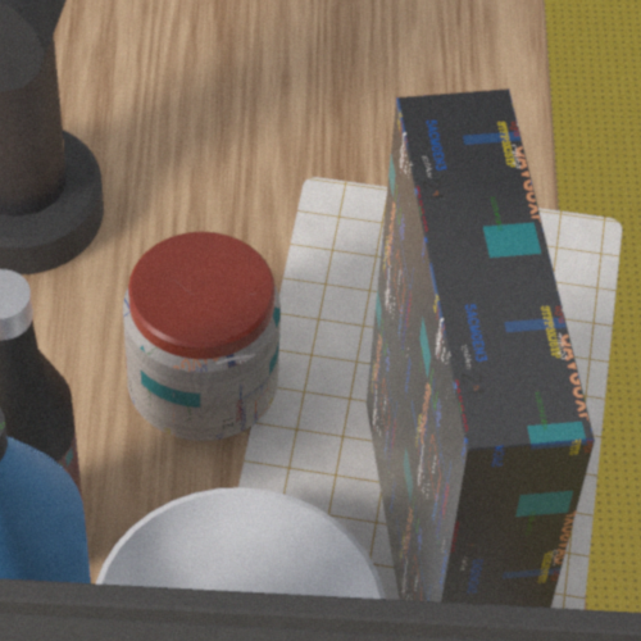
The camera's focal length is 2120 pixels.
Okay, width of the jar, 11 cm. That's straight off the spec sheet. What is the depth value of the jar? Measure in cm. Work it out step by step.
Actual span ~ 11.0 cm (as stated)
Opposite edges: (124, 335), (278, 335)
Span in pixels = 278 - 124 = 154 px
Depth = focal length * actual span / span in pixels = 2120 * 11.0 / 154 = 151.4 cm
